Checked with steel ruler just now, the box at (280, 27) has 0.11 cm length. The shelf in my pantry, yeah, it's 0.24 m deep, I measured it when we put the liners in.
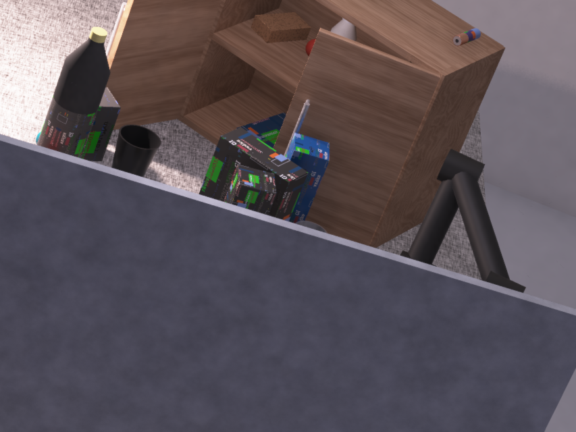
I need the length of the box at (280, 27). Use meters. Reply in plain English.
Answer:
0.11 cm can't be right. It looks like about 0.11 m.
